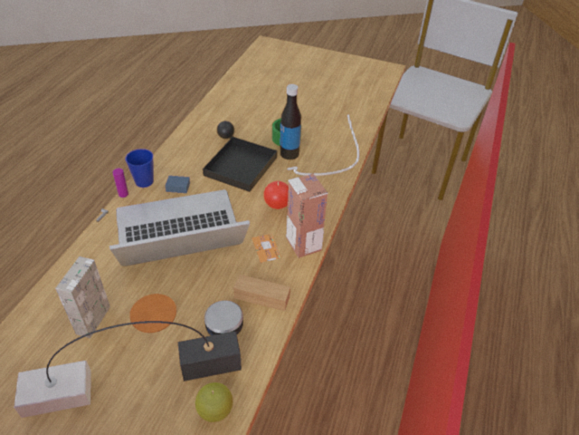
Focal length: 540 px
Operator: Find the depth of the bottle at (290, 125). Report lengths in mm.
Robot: It's about 1529 mm away.
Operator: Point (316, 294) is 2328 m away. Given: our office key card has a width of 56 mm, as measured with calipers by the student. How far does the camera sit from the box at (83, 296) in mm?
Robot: 1096 mm or so.
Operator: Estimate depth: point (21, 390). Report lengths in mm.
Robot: That's 1024 mm.
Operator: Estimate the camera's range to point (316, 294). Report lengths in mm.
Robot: It looks closer to 2328 mm, so I'd double-check that 2328 m.
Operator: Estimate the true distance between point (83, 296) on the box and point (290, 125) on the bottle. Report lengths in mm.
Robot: My estimate is 739 mm.
